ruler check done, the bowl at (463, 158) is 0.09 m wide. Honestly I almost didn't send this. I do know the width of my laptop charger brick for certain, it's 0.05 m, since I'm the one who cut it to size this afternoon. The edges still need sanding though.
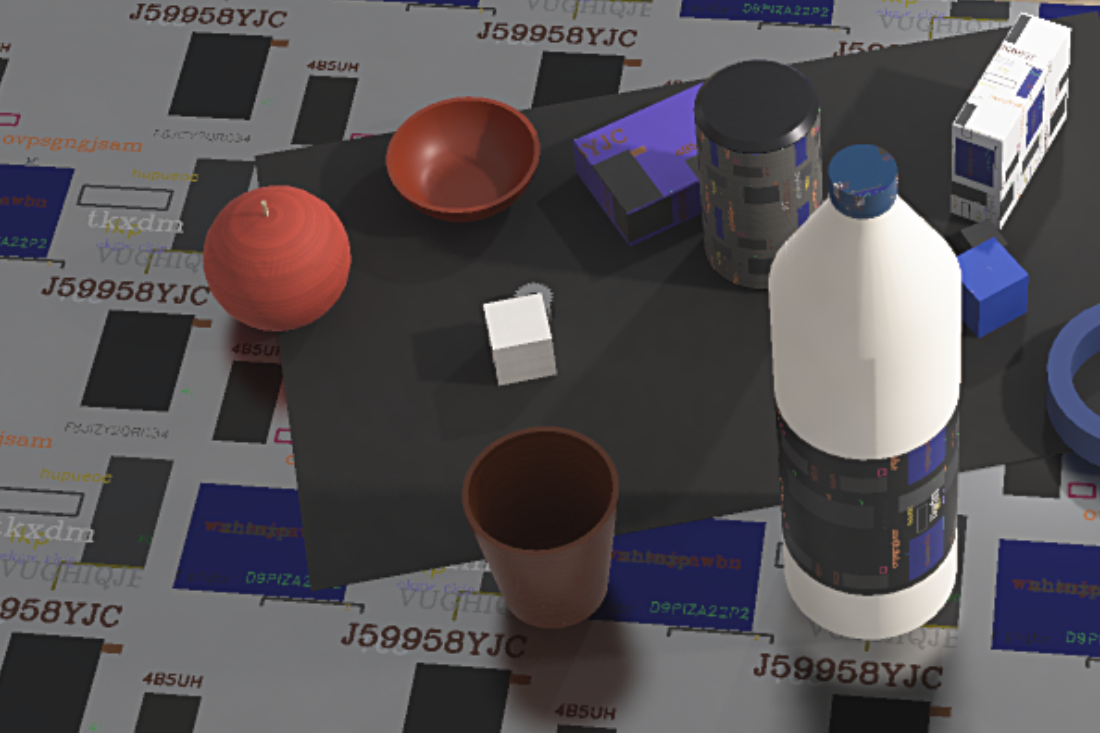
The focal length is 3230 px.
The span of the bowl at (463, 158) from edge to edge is 0.09 m.
